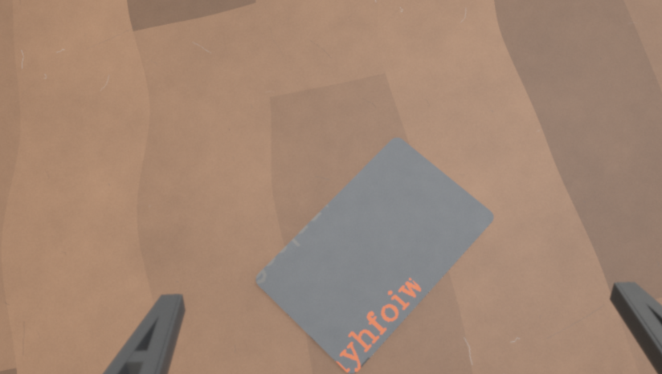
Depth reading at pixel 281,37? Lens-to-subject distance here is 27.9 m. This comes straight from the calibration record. It looks closer to 27.9 centimeters, so I'd double-check that 27.9 m.
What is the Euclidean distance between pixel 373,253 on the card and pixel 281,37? 11.1 centimeters.
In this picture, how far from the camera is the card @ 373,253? 24 centimeters.
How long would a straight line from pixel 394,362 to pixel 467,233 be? 5.8 centimeters.
